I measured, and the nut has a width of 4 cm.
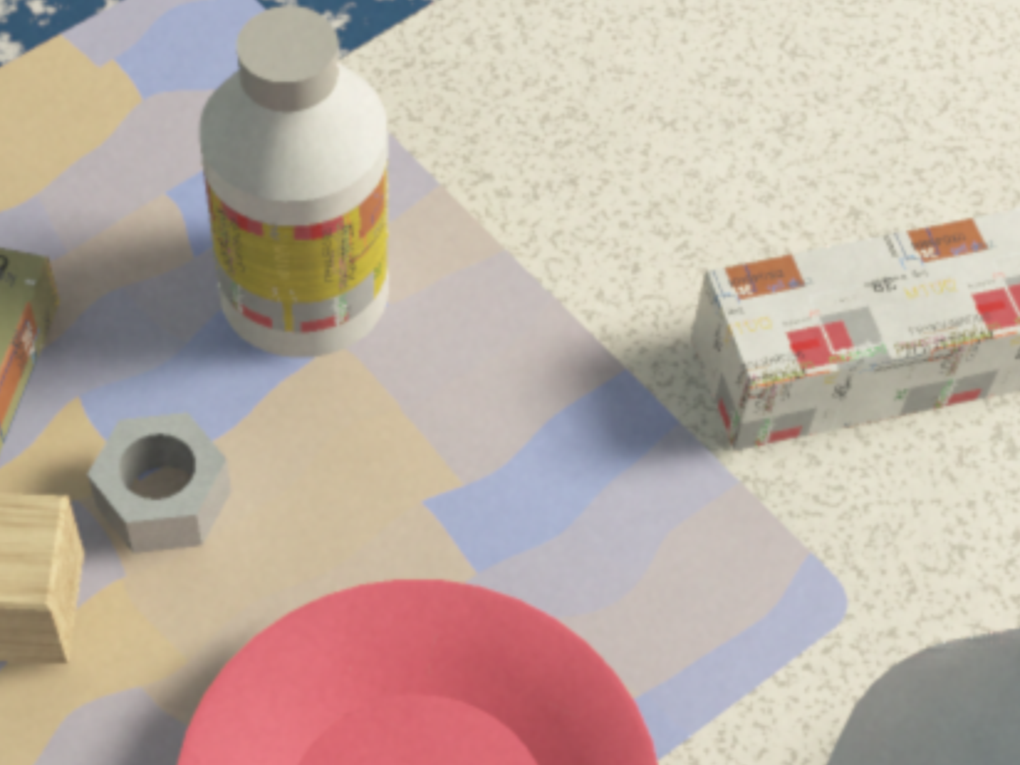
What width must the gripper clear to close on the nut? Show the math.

Actual span ≈ 4.0 cm (as stated)
There's nothing to calculate: the width is 4.0 cm.
